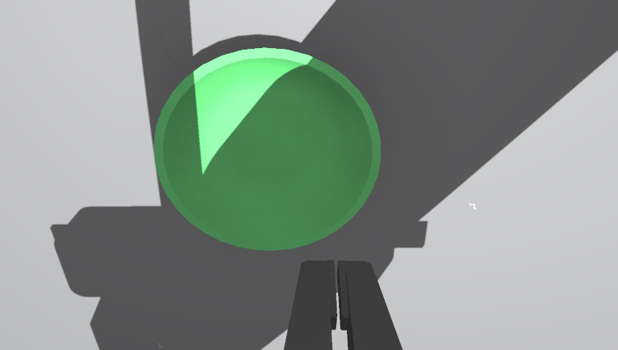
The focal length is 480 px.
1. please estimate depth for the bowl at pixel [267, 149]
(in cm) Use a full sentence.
The bowl at pixel [267, 149] has a depth from the camera of 17.9 cm.
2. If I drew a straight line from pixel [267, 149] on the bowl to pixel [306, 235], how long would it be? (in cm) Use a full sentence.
Pixel [267, 149] on the bowl and pixel [306, 235] are 3.6 cm apart.
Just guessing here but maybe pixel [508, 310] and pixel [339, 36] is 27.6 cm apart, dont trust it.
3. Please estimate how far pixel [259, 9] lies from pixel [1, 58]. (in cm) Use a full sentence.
Measured in 3D, the distance from pixel [259, 9] to pixel [1, 58] is 8.9 cm.
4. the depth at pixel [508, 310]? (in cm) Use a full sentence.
The range from the camera to pixel [508, 310] is 23.3 cm.
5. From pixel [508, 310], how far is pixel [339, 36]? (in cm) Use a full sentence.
Pixel [508, 310] and pixel [339, 36] are 15.8 cm apart.
